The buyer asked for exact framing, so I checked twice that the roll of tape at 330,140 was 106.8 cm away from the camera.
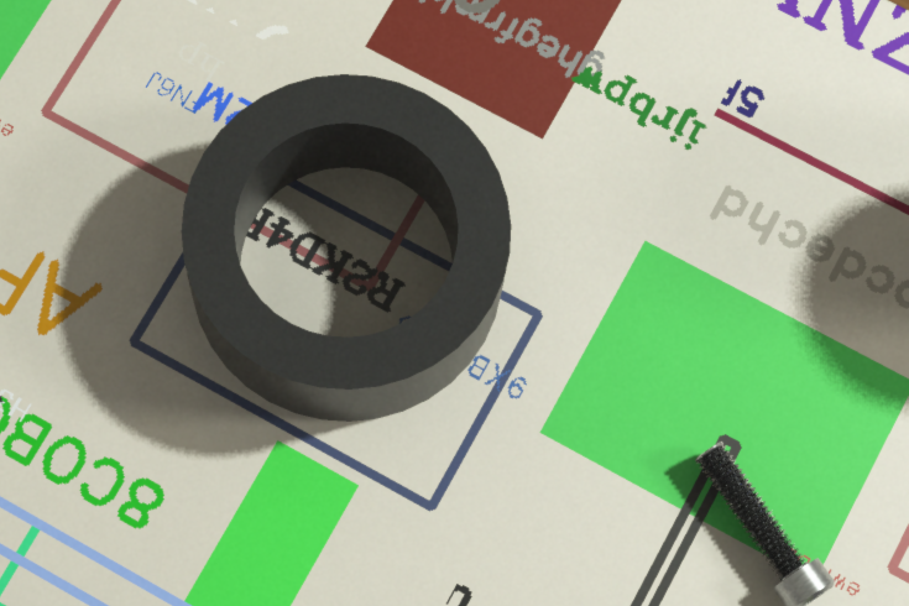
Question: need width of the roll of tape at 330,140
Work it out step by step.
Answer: Depth ≈ 106.8 cm (given)
Edges: (183, 247), (510, 247)
Span in the image = 510 − 183 = 327 px
Focal length ≈ 2500 px
True span = depth × span in the image / focal length = 106.8 × 327 / 2500 = 14.0 cm
